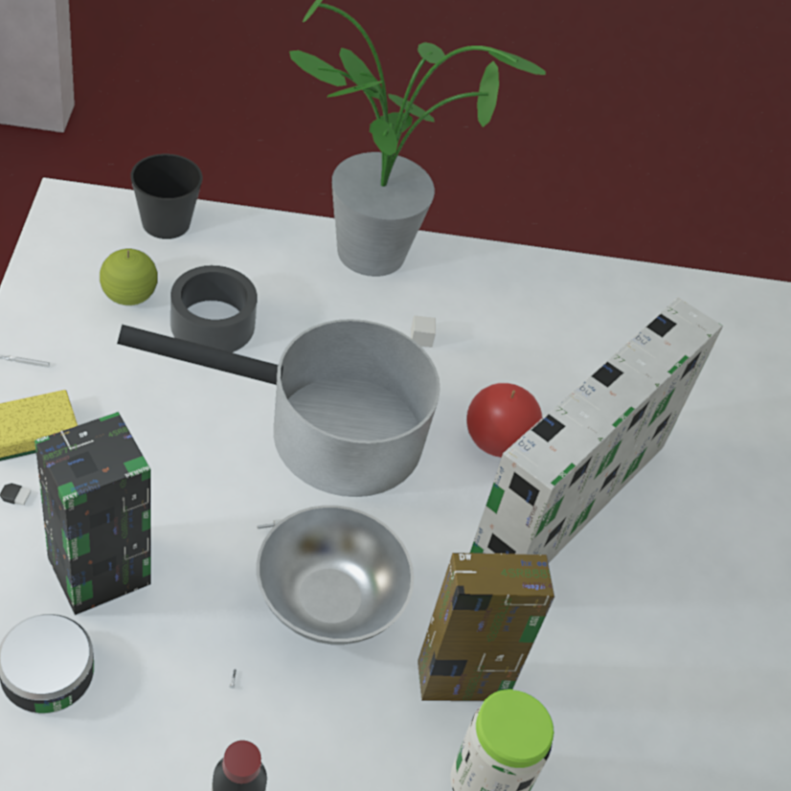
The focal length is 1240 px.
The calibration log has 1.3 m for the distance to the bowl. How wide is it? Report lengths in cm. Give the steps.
Depth = 130.0 cm (as stated)
Endpoints: (257, 574), (413, 574)
Apparent span = 413 - 257 = 156 px
Actual span = depth * apparent span / focal length = 130.0 * 156 / 1240 = 16.4 cm
